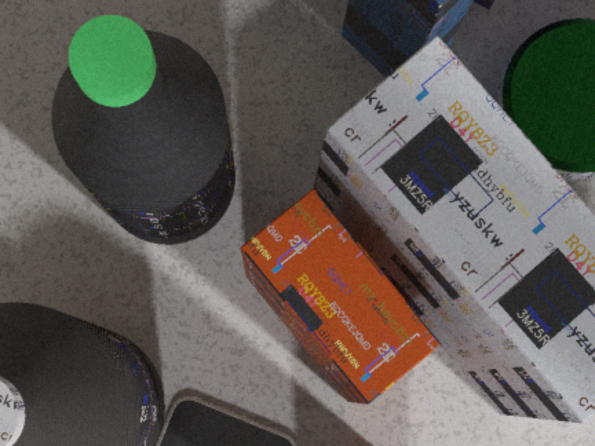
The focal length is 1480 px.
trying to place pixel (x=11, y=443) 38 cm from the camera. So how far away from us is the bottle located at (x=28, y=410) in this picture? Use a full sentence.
The depth of the bottle located at (x=28, y=410) is 52.4 cm.
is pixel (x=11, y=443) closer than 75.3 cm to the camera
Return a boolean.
true
